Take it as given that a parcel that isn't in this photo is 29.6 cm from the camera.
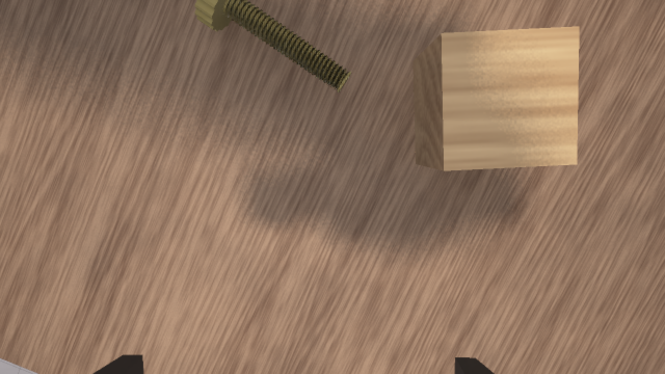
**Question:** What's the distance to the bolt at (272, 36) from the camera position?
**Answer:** Approximately 18.5 cm

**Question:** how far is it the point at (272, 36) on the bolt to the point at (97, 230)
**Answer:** Approximately 13.6 cm

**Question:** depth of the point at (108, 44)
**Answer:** Approximately 20.2 cm

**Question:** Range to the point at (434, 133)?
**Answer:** Approximately 16.8 cm

